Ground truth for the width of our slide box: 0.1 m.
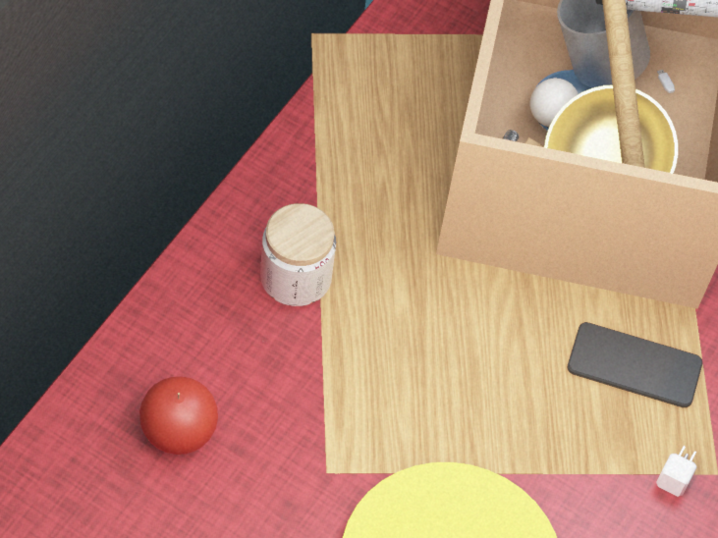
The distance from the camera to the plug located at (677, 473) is 2.08 m.
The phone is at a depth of 2.17 m.
